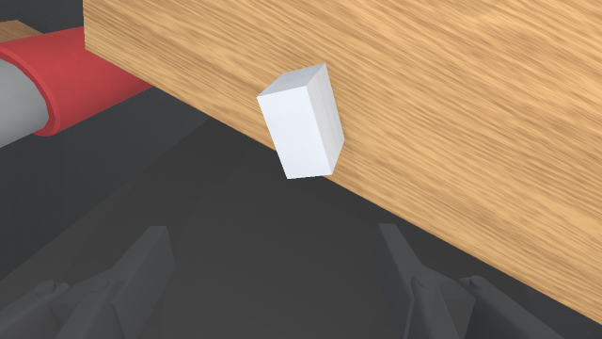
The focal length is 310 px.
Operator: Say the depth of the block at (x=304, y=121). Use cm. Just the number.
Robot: 18.6
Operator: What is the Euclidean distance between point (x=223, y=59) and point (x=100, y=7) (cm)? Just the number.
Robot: 10.6
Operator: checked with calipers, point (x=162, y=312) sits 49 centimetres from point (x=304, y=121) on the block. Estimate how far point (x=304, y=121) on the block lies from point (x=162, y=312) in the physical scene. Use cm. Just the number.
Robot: 49
